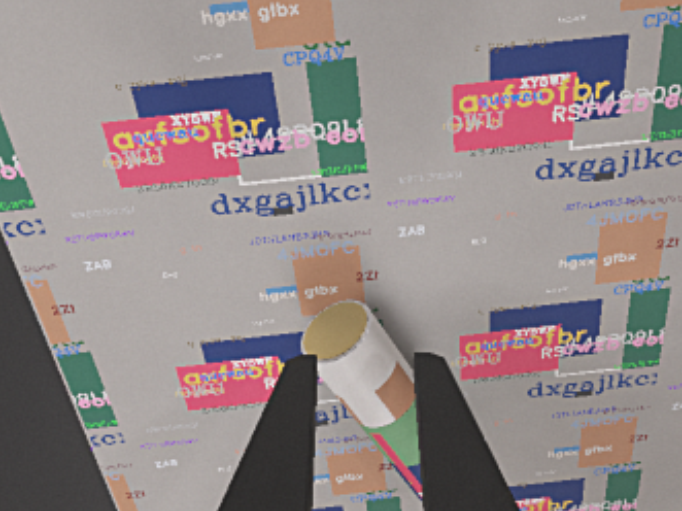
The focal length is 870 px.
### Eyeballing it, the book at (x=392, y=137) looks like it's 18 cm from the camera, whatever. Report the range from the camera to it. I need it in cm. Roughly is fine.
14

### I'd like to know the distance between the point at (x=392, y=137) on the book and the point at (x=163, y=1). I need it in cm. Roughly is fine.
4

